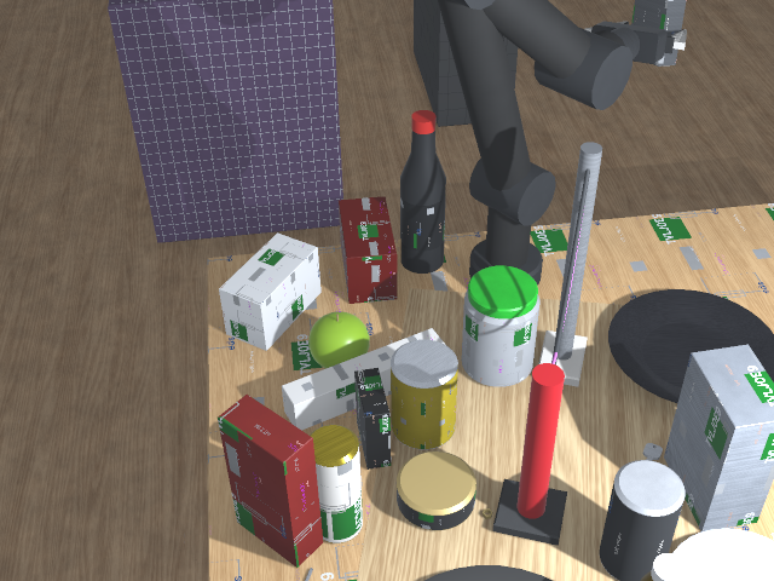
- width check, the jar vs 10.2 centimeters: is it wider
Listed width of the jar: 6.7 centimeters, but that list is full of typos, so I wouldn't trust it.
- Nope
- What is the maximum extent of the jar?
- Around 14.3 centimeters
